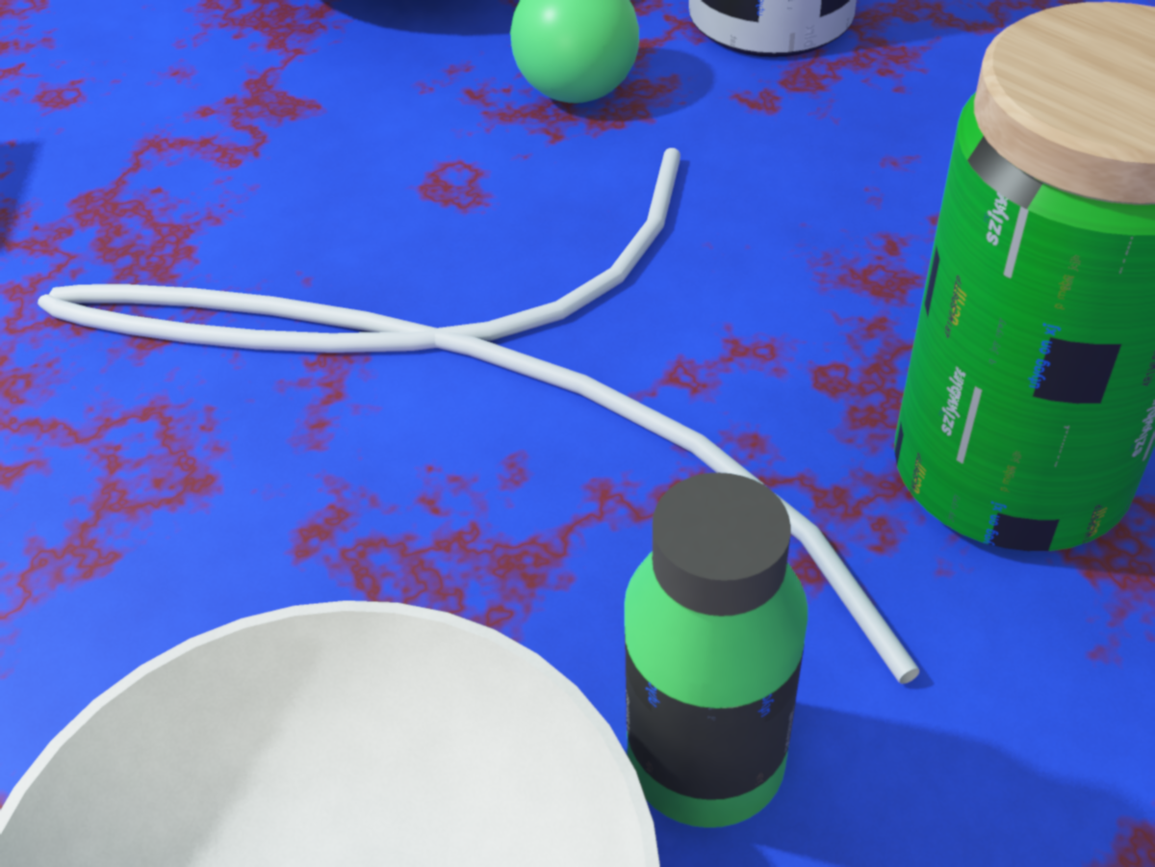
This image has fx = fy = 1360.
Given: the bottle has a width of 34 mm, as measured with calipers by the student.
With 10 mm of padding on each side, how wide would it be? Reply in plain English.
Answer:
It works out to 54 mm.
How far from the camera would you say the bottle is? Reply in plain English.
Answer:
The camera is 249 mm from the bottle.
